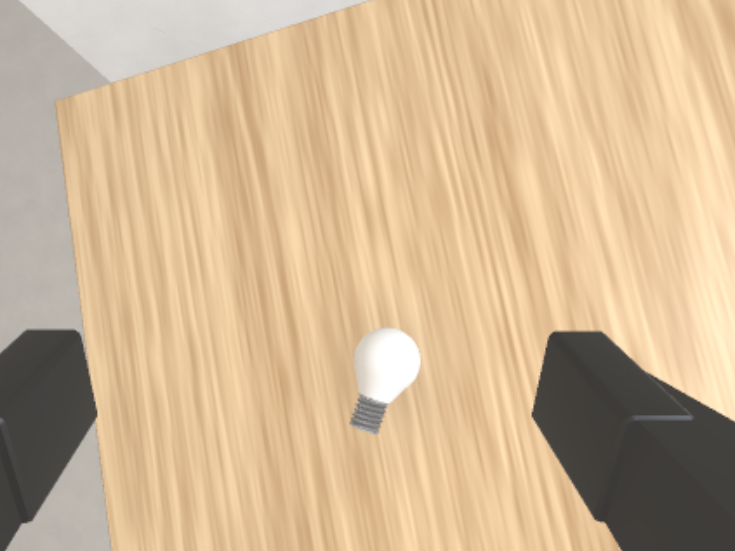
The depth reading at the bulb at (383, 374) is 22 cm.
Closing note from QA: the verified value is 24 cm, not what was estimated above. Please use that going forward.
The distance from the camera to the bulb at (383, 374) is 24 cm.
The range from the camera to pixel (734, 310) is 26 cm.
